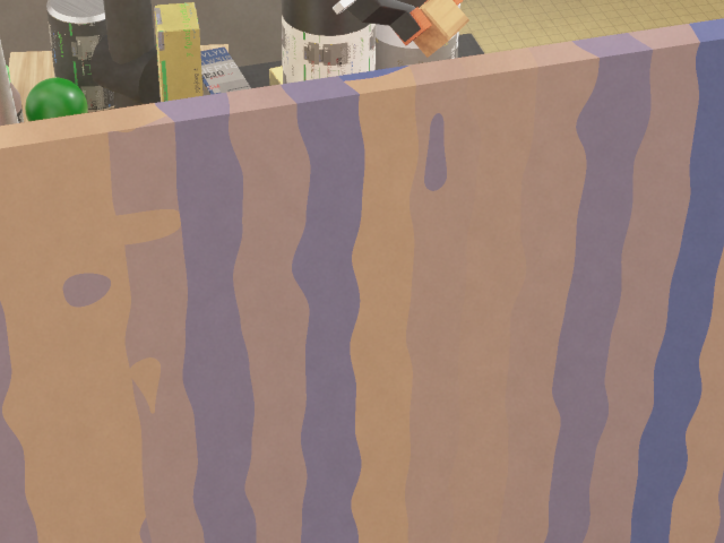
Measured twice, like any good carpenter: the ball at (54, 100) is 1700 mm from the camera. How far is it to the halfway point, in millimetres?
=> 850 mm
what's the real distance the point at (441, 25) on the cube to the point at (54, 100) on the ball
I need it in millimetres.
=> 594 mm
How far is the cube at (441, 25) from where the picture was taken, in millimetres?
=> 1226 mm
